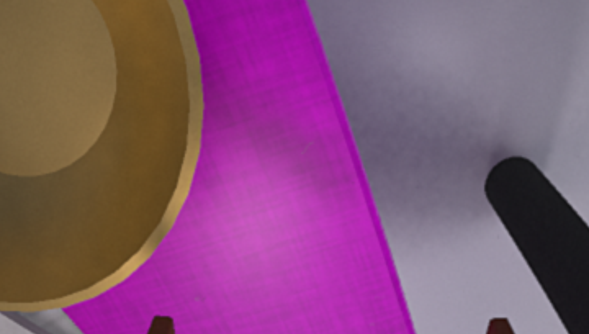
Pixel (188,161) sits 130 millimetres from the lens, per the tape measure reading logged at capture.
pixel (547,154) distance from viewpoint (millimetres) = 808
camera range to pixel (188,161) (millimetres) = 130
